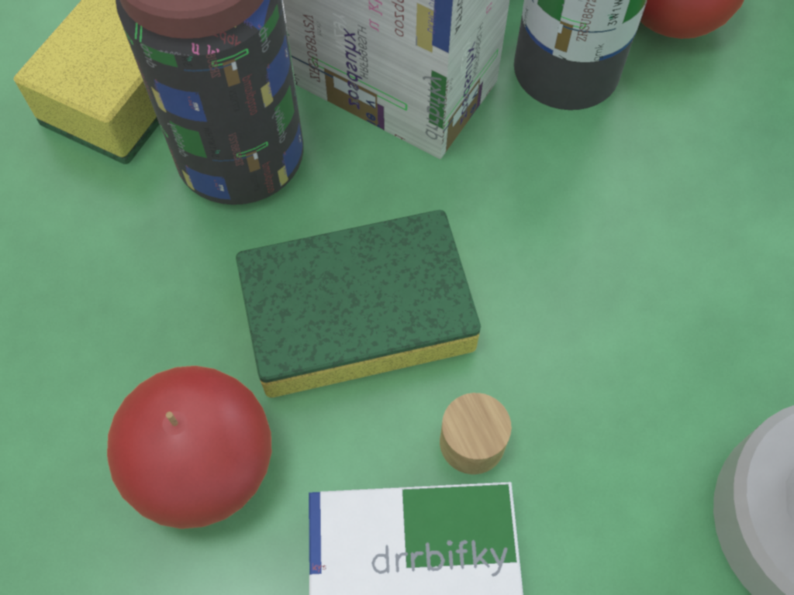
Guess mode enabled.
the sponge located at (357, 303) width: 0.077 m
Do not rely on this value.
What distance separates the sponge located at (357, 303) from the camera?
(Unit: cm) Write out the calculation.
True span ≈ 7.0 cm
Edges: (342, 230), (374, 373)
Span in pixels = √((374 − 342)² + (373 − 230)²) = 147 px
Focal length ≈ 920 px
Depth = focal length × true span ÷ span in pixels = 920 × 7.0 ÷ 147 = 43.8 cm
